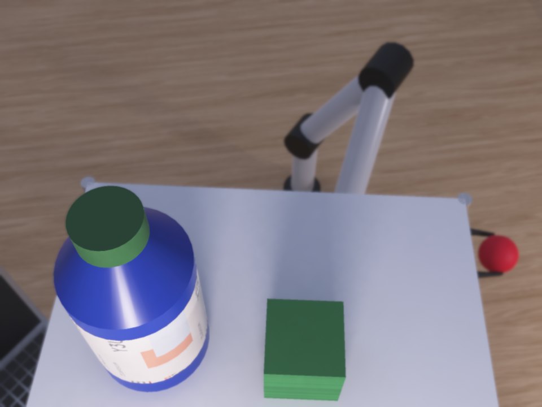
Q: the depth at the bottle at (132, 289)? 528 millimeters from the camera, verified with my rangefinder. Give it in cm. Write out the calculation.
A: Distance from the camera = 52.8 cm (from the question)
No estimate is needed, so the answer is 52.8 cm.
